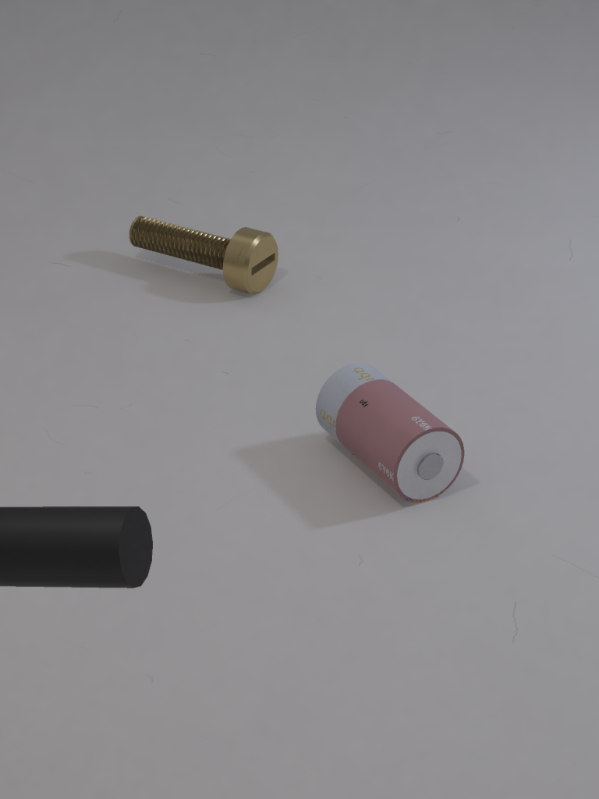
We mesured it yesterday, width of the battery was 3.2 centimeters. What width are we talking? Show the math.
Real size = 3.2 cm (given)
There's nothing to calculate: the width is 3.2 cm.
